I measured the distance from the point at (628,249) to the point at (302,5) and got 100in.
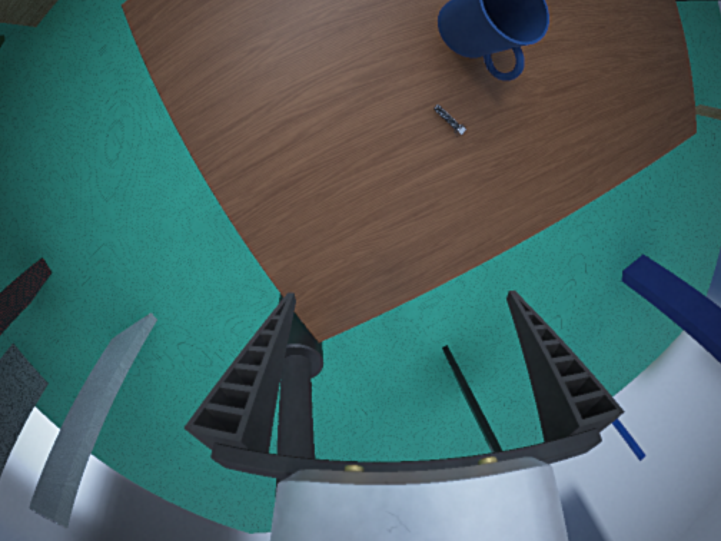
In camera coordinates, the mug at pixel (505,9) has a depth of 9.1in.
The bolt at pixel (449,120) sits 12.8in from the camera.
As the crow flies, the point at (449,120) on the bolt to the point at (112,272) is 67.5in.
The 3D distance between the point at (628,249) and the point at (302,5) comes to 100in.
